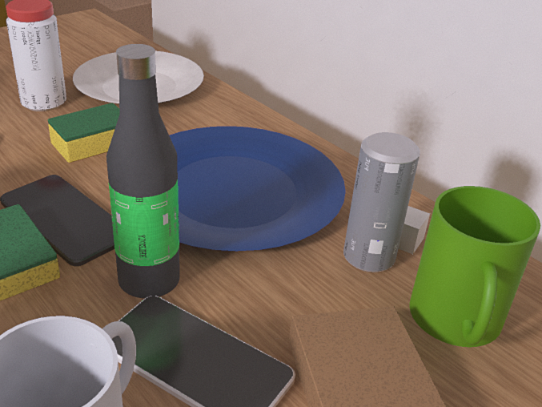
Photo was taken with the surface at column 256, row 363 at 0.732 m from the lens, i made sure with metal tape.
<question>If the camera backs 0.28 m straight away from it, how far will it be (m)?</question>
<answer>1.012</answer>
